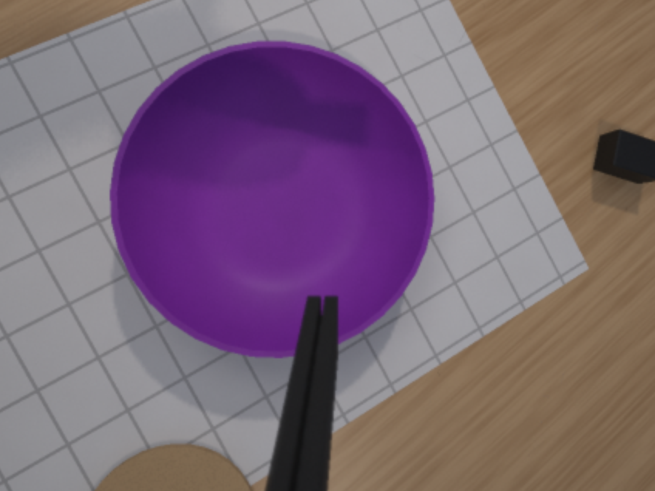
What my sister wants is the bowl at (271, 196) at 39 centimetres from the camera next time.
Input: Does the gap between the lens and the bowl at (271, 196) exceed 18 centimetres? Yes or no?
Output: yes
